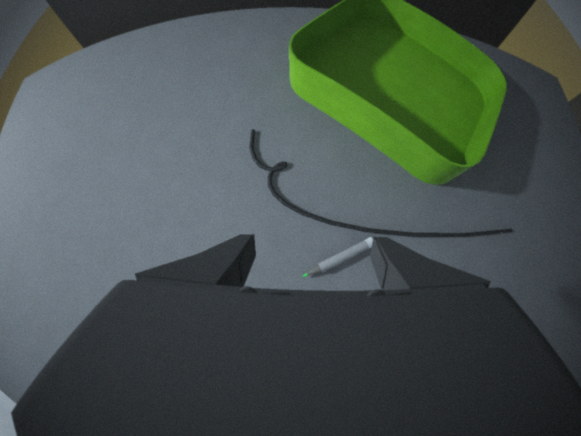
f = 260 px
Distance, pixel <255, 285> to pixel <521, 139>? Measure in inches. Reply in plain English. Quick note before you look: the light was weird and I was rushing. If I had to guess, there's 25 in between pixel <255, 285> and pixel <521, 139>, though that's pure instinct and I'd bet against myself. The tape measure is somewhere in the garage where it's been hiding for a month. About 22 in.
